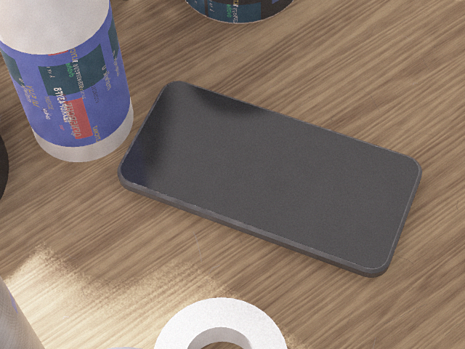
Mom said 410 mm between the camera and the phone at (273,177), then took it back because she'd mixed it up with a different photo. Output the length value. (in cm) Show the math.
Depth ≈ 44.9 cm
Endpoints: (140, 126), (404, 222)
Span in the image = sqrt((404 - 140)^2 + (222 - 126)^2) = 281 px
Focal length ≈ 890 px
Actual span = depth * span in the image / focal length = 44.9 * 281 / 890 = 14.2 cm
